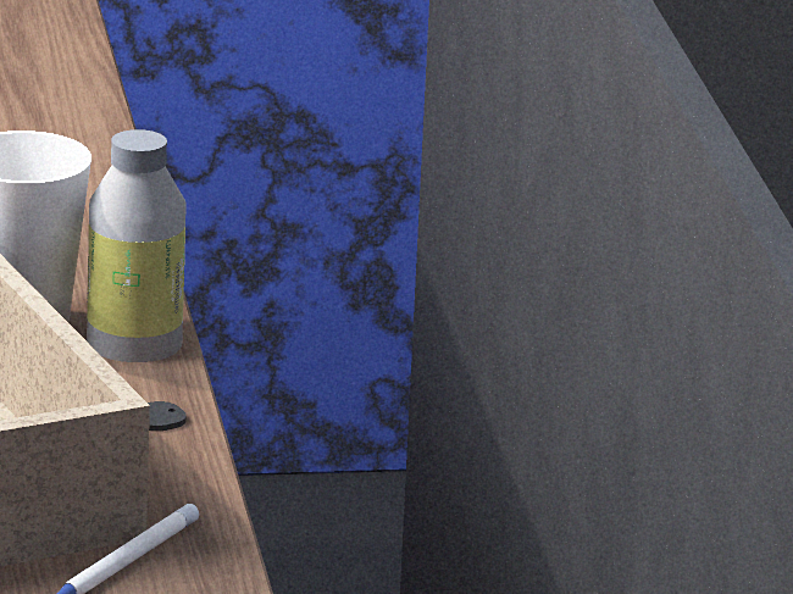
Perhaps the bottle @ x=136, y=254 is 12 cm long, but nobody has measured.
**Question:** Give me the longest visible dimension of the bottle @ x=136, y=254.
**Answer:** 13 cm

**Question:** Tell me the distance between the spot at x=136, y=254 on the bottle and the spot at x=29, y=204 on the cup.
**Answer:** 6 cm

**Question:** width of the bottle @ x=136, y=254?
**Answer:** 5 cm

